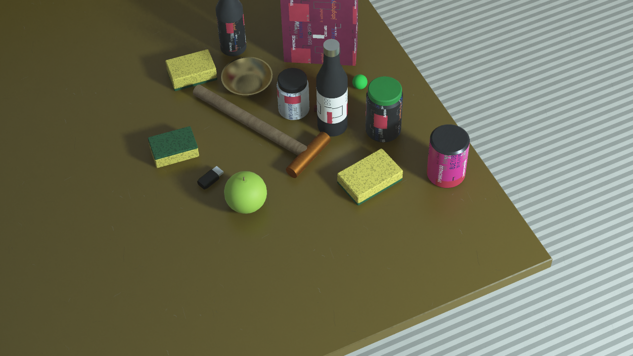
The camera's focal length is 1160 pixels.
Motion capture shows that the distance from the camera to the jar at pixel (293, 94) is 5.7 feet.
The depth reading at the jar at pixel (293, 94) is 5.7 feet.
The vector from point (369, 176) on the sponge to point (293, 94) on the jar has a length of 0.6 feet.
